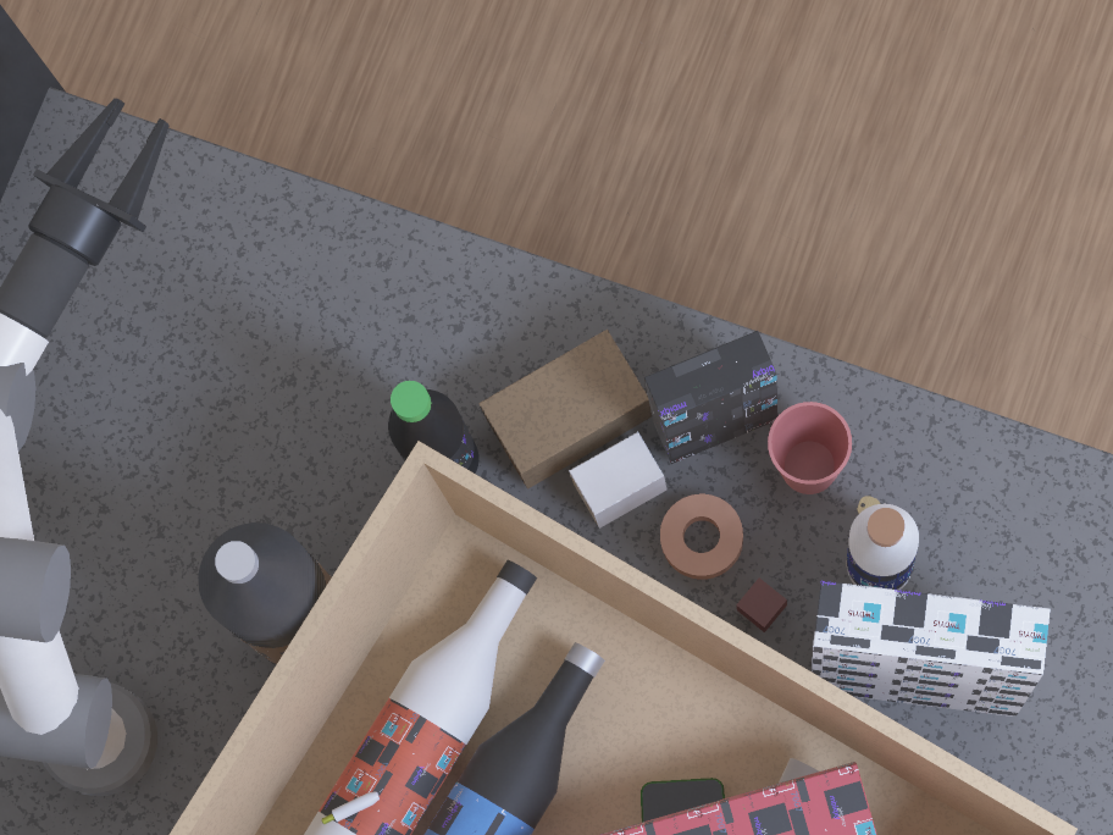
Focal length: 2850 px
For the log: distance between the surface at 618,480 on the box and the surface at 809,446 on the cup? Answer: 0.18 m
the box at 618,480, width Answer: 0.07 m
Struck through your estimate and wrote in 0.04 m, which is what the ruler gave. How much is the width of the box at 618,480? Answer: 0.04 m
